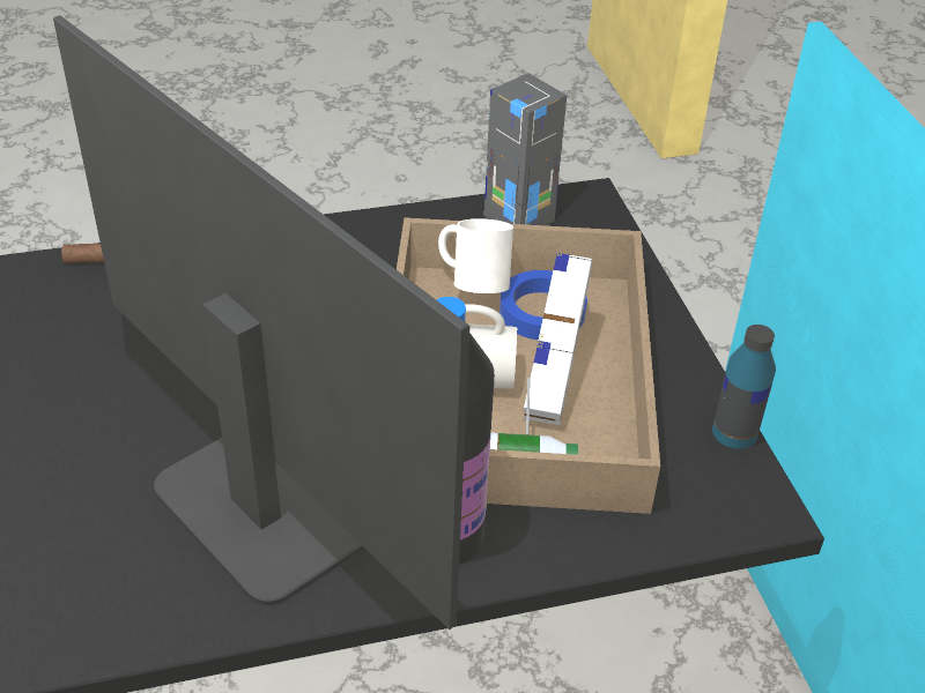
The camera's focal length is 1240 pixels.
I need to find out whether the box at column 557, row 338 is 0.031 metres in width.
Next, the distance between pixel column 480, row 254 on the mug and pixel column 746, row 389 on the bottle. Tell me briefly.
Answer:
About 0.362 metres, straight-line.
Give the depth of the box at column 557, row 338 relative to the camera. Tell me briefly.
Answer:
I'd say 1.413 metres.
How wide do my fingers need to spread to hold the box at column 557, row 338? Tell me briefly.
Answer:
My estimate is 0.042 metres.
